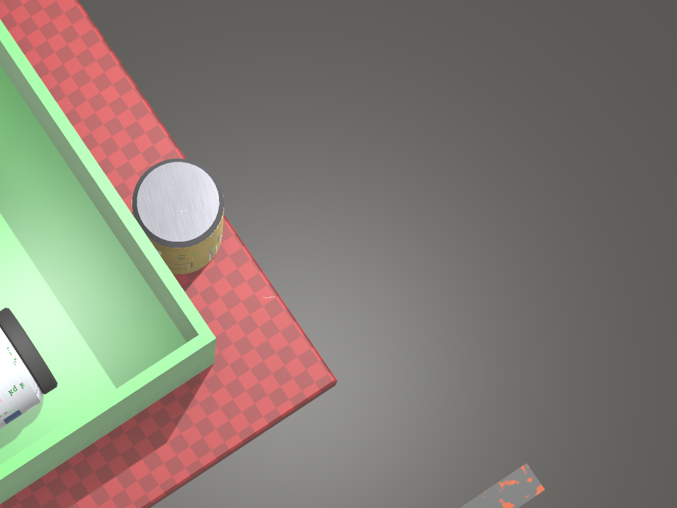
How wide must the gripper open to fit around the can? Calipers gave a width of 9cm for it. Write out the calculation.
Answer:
True span = 9.0 cm (your figure)
No estimate is needed, so the answer is 9.0 cm.
